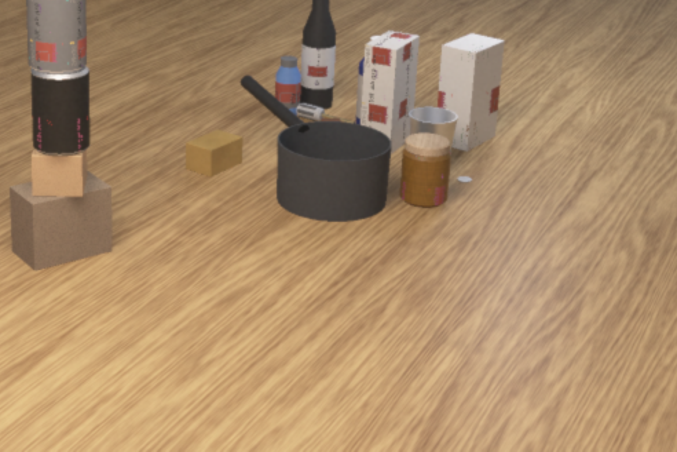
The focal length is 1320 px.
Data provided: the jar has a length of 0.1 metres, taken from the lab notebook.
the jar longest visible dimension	0.1 metres
